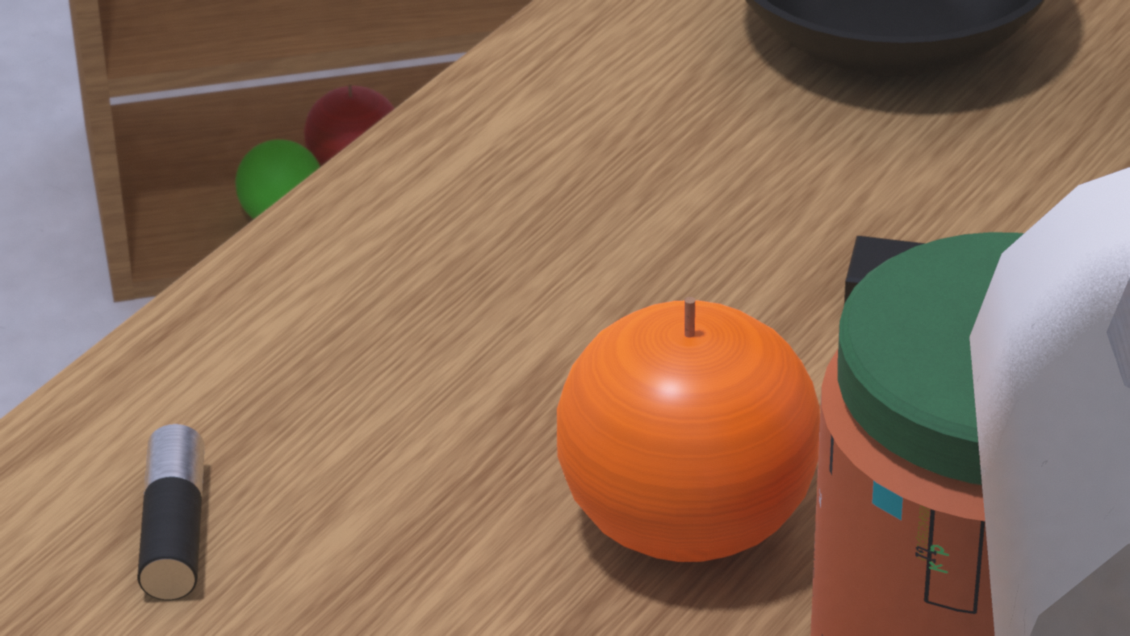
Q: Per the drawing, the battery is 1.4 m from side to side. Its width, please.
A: Roughly 1.4cm. The 1.4 m figure must have the wrong number or unit.
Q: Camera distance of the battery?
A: 75.8cm from the camera.
